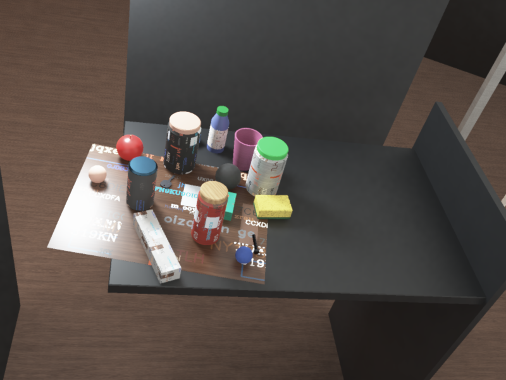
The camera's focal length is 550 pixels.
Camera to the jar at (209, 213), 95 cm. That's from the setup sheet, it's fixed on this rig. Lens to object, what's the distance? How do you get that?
Distance from the camera = 95.0 cm (your figure)
There's nothing to calculate: the depth is 95.0 cm.
